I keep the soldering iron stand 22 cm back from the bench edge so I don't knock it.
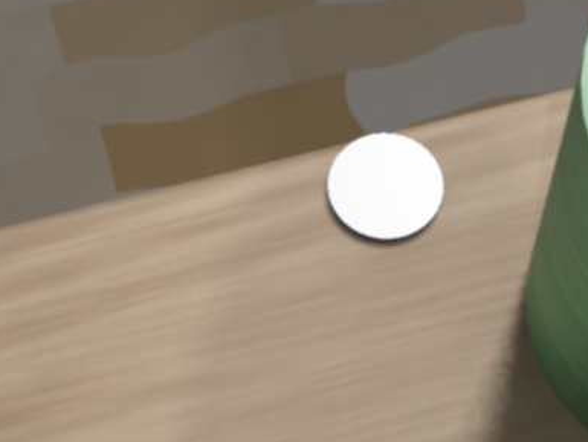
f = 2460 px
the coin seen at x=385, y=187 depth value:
52 cm
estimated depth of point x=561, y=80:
152 cm
